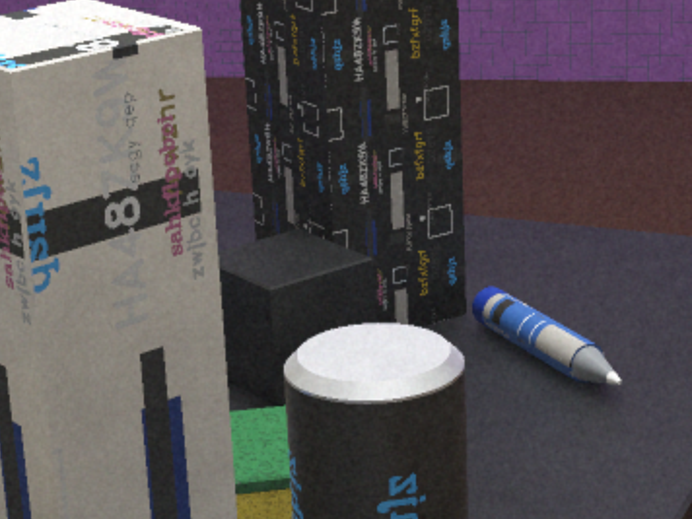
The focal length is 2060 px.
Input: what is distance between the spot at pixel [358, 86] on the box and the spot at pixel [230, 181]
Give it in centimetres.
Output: About 262.6 centimeters
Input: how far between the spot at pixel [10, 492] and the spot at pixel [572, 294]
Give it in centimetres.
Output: About 38.7 centimeters
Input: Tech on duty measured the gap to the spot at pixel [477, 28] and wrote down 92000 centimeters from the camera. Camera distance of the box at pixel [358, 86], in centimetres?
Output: About 92.5 centimeters
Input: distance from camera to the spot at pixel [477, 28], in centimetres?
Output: Roughly 407.1 centimeters. The 92000 centimeters figure must have the wrong number or unit.
